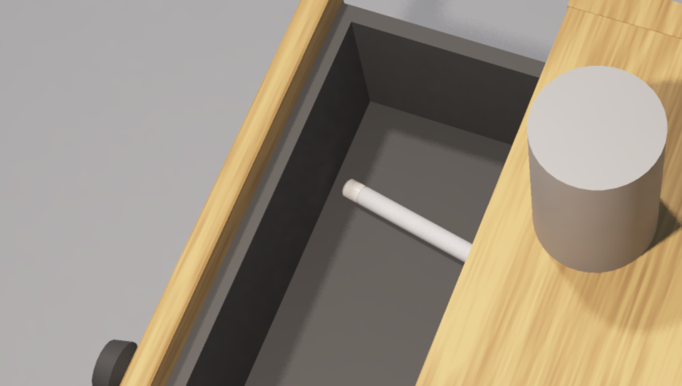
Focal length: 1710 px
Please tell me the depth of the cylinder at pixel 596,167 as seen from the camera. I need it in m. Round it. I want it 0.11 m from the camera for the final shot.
~0.6 m
